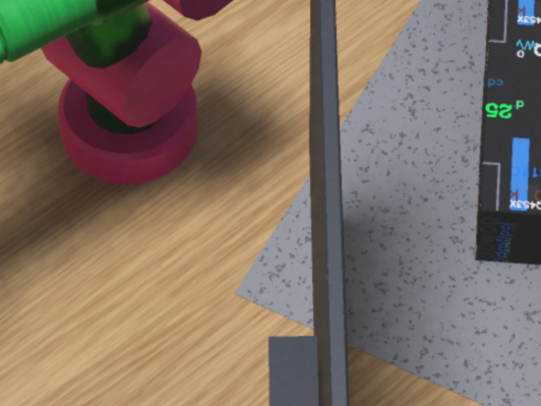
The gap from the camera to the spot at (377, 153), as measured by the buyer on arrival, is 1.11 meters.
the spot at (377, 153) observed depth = 1.11 meters
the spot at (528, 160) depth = 1.05 meters
